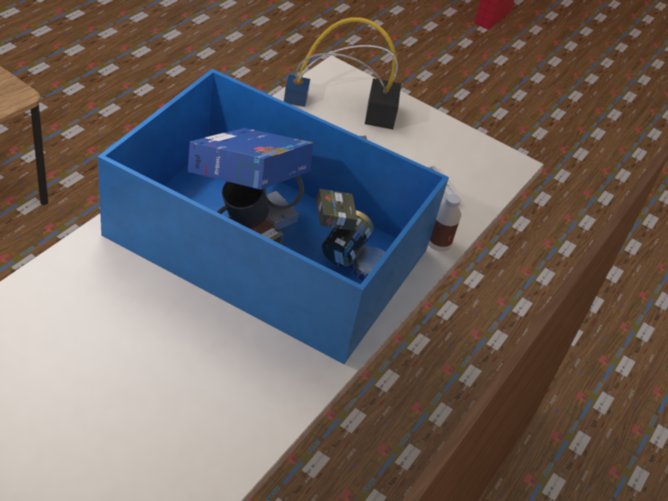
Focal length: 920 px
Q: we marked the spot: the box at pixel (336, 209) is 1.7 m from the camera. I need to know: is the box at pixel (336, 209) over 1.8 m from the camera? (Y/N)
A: N
